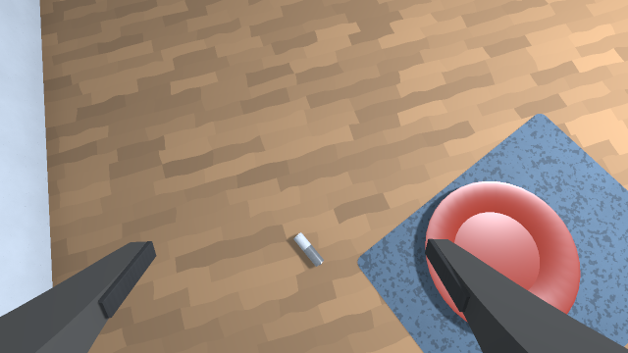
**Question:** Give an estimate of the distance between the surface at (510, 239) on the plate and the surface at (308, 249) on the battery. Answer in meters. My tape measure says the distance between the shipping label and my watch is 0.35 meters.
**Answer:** Approximately 0.28 meters.

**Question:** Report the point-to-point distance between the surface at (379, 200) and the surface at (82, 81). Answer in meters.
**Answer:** Around 0.54 meters.

